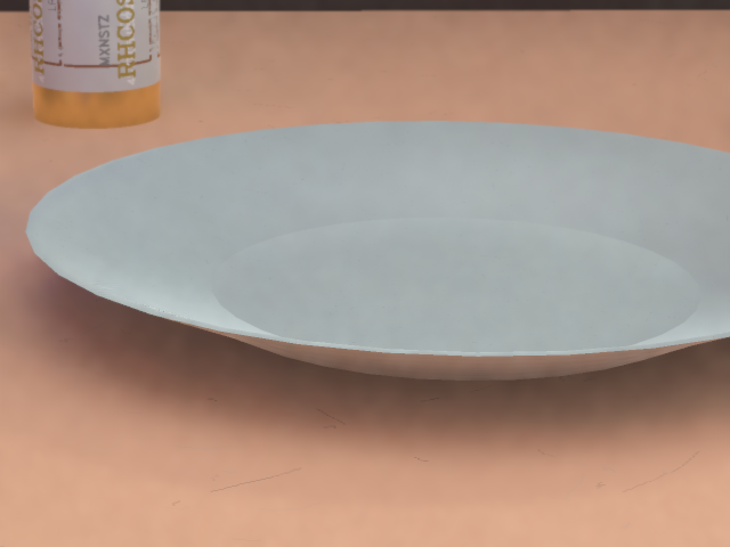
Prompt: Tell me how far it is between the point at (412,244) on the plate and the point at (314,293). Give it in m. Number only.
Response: 0.062

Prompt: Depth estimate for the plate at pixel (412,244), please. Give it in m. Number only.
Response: 0.7

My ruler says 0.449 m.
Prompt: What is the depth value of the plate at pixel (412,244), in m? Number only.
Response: 0.449

